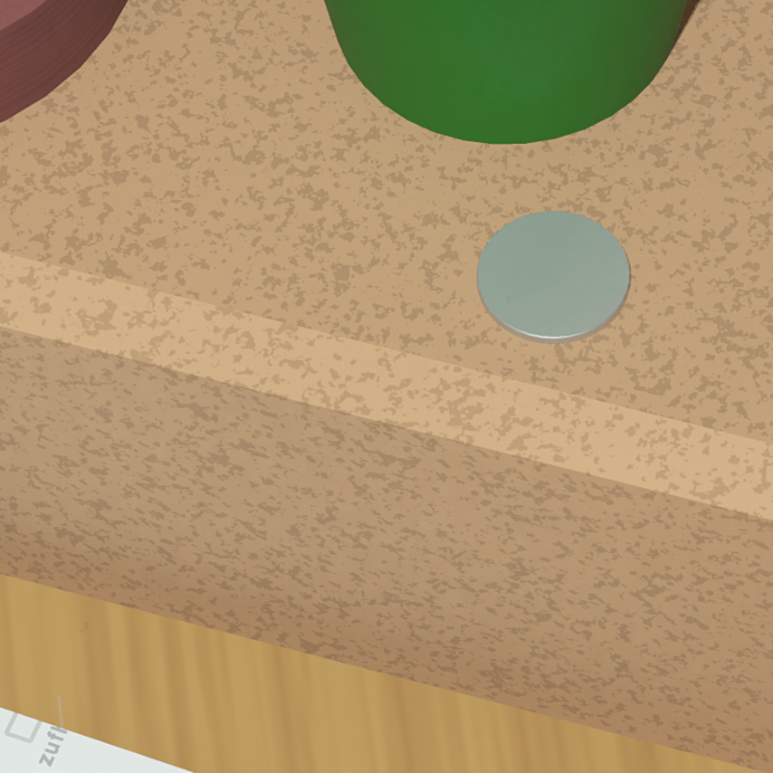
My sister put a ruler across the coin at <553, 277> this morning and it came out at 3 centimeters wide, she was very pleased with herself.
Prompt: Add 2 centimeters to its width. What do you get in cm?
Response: 5

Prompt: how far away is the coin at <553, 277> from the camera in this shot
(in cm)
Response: 96.5

